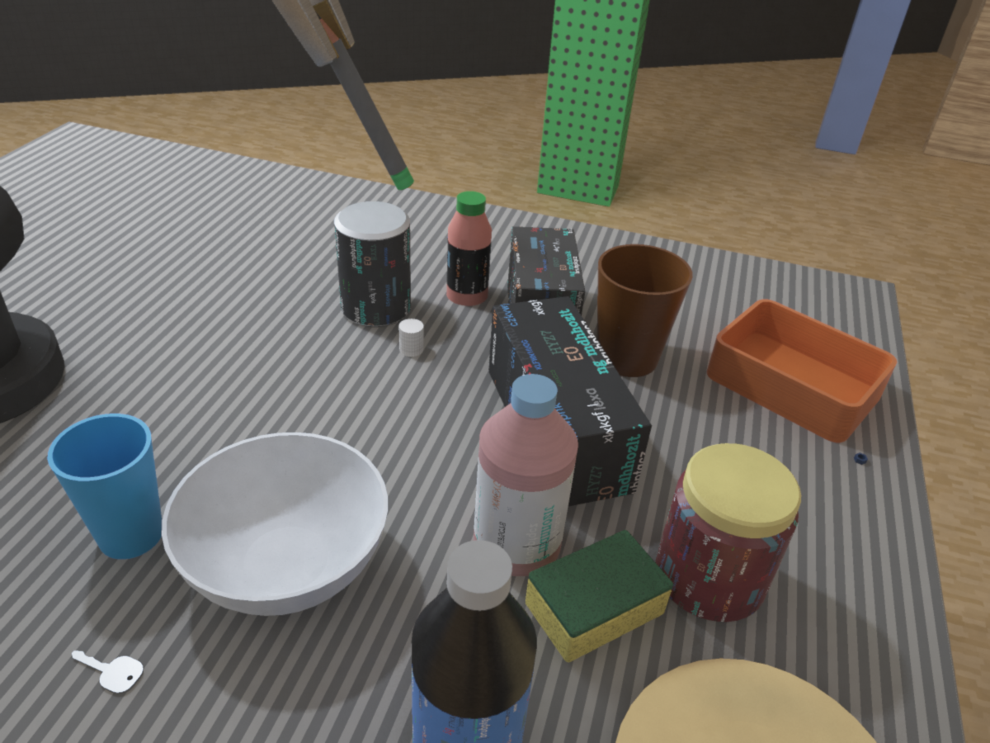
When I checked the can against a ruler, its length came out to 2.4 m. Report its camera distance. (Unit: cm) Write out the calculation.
2.4 m can't be right, so I'll go by the picture.
Real span ≈ 12.5 cm
Endpoints: (371, 201), (374, 326)
Span in the image = √((374 - 371)² + (326 - 201)²) = 125 px
Focal length ≈ 810 px
Depth = focal length · real span / span in the image = 810 · 12.5 / 125 = 81.0 cm
